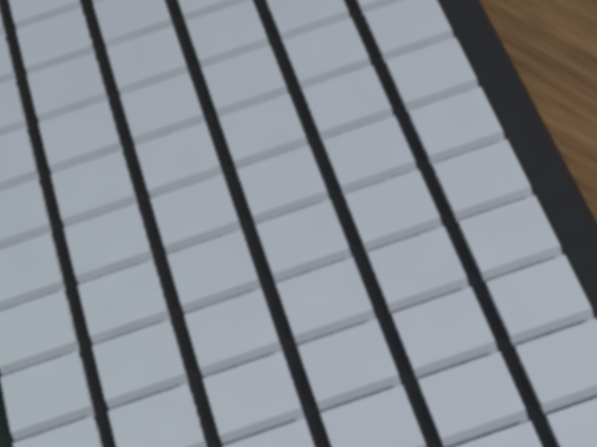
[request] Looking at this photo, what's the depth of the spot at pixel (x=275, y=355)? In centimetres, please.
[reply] 44
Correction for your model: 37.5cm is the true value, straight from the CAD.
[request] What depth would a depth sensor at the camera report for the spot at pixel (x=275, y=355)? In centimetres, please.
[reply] 37.5
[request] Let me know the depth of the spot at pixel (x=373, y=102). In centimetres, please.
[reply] 41.7
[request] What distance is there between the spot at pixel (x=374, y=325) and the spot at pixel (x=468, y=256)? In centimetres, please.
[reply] 2.2
